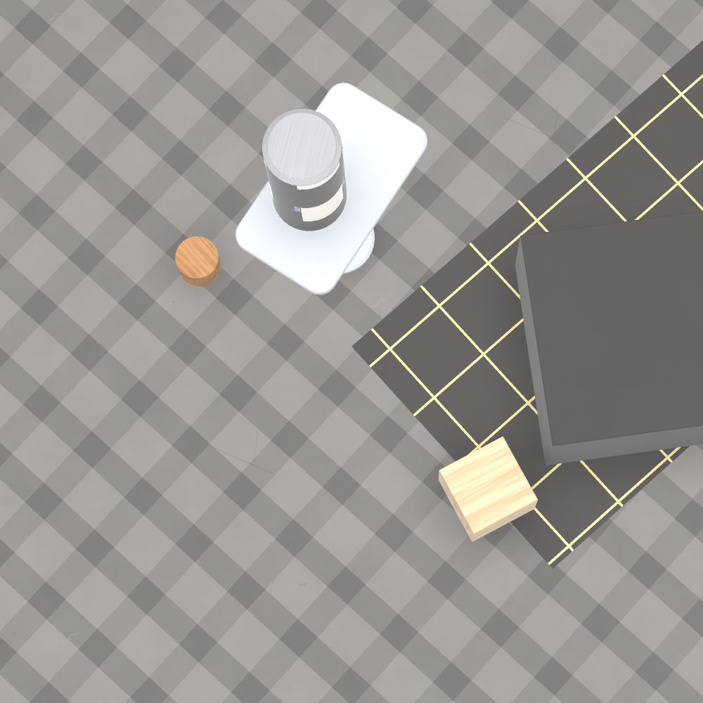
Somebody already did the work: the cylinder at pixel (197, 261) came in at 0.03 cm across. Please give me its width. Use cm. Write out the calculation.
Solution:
0.03 cm can't be right, so I'll go by the picture.
Depth ≈ 190.1 cm
Endpoints: (178, 268), (218, 254)
Span in pixels = √((218 − 178)² + (268 − 254)²) = 42 px
Focal length ≈ 2470 px
Physical span = depth × span in pixels / focal length = 190.1 × 42 / 2470 = 3.2 cm
